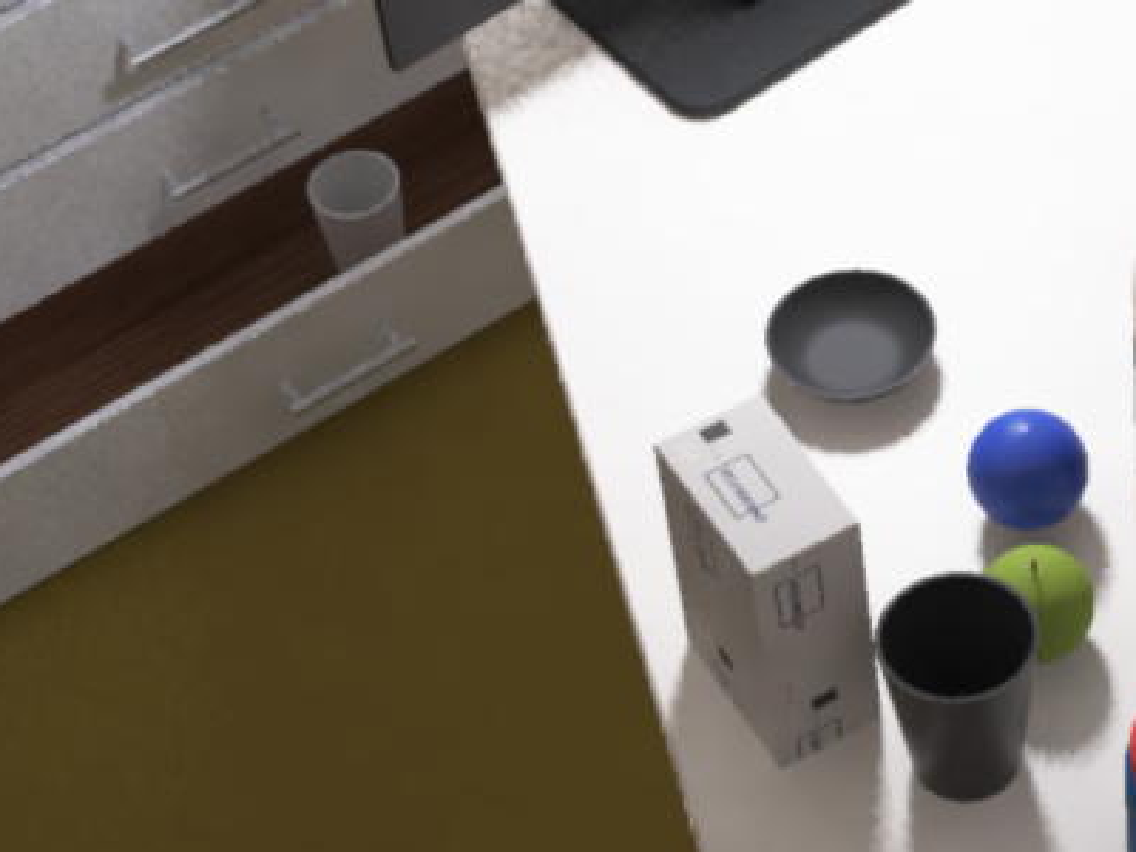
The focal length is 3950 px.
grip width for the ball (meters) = 0.06
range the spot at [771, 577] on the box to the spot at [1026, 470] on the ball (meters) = 0.21
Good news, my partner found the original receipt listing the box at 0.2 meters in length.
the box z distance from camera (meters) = 2.03
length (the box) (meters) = 0.2
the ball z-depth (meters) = 2.2
